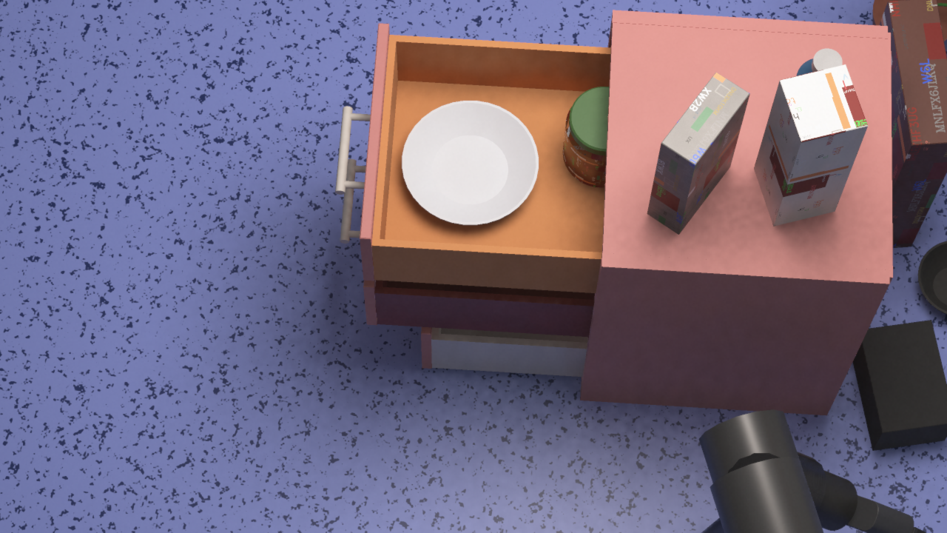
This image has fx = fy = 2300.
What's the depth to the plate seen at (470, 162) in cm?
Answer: 261 cm
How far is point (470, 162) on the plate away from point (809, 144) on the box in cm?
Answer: 49 cm
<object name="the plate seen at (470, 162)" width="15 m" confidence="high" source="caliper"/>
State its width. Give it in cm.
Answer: 15 m can't be right. It looks like about 15 cm.
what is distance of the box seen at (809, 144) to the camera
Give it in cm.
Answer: 226 cm
